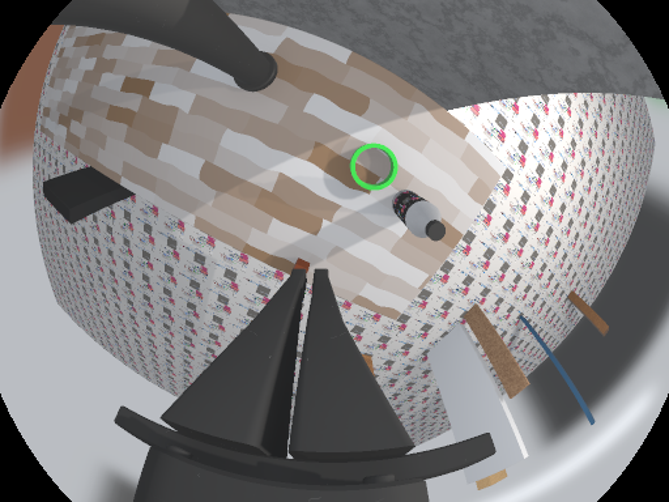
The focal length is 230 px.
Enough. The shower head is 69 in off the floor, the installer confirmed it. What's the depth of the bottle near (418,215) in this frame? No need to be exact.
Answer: In camera coordinates, the bottle near (418,215) has a depth of 13 in.
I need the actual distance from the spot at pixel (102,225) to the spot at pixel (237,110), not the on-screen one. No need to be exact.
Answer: Measured in 3D, the distance from the spot at pixel (102,225) to the spot at pixel (237,110) is 91 in.
